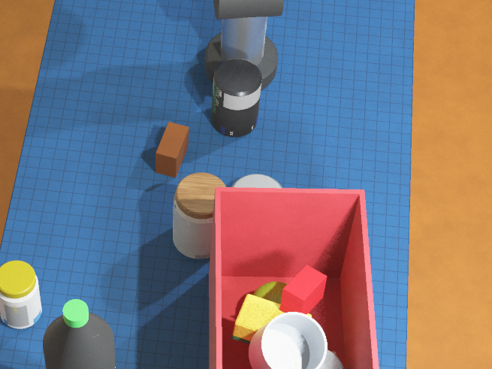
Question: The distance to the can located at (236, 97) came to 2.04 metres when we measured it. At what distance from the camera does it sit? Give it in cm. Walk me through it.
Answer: Distance from the camera ≈ 204.0 cm (as stated)
Answer: 204.0 cm
